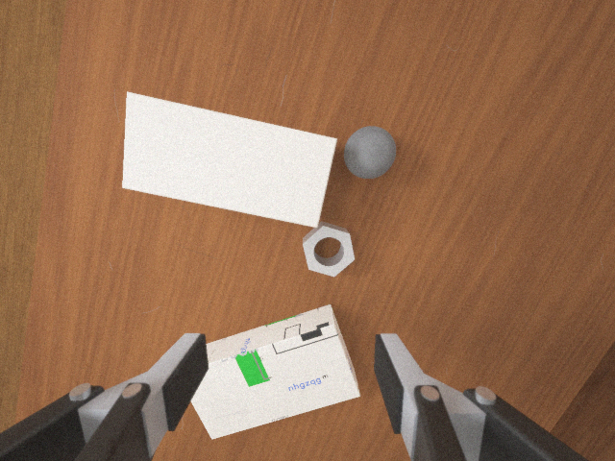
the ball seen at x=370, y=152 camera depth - 0.167 m
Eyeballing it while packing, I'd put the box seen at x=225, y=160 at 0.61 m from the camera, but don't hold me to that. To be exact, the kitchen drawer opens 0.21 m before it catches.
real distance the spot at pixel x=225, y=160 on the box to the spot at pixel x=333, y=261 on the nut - 0.116 m
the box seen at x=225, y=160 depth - 0.156 m
